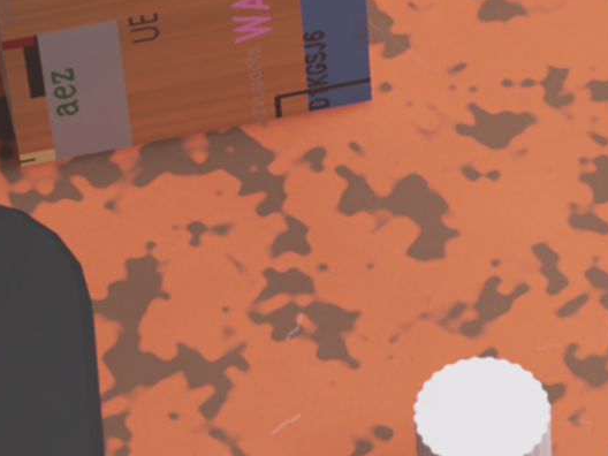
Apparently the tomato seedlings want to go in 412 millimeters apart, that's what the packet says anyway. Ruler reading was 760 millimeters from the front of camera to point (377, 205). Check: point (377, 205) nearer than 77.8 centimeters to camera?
Yes
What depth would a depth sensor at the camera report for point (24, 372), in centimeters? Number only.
73.1
